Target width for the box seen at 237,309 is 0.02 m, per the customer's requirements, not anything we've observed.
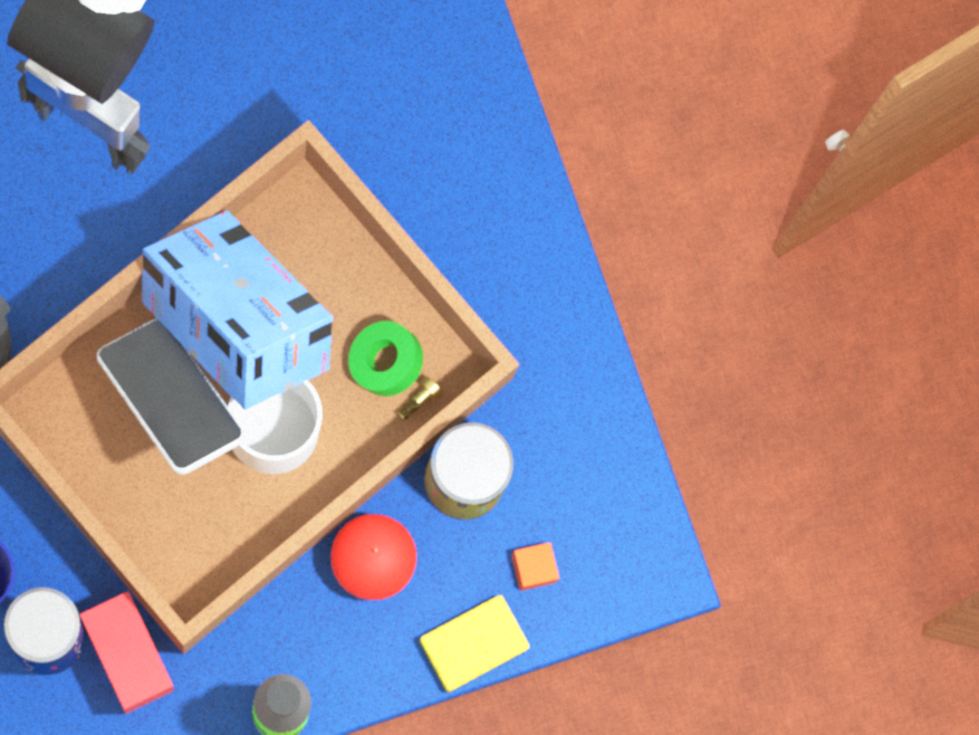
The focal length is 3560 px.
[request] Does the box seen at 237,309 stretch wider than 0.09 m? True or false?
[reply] True.
